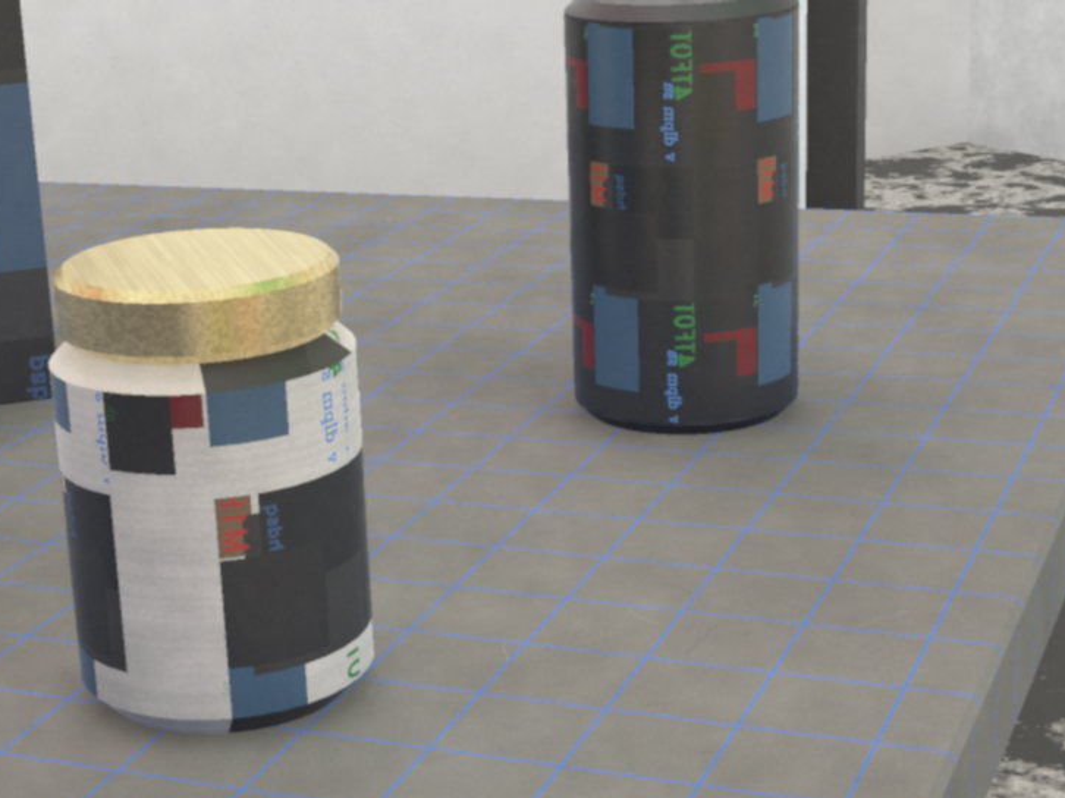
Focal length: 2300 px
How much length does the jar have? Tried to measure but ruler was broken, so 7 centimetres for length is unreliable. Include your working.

Depth ≈ 48.5 cm
Opposite edges: (192, 231), (234, 731)
Apparent span = √((234 − 192)² + (731 − 231)²) = 502 px
Real span = depth × apparent span / focal length = 48.5 × 502 / 2300 = 10.6 cm
